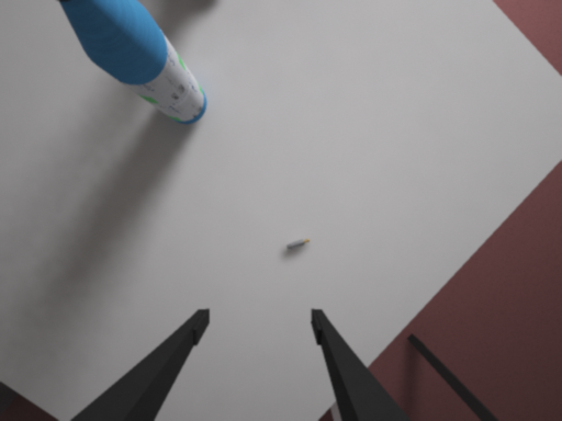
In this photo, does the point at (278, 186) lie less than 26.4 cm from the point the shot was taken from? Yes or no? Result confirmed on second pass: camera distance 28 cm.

no

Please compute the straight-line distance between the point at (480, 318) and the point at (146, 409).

159.6 cm

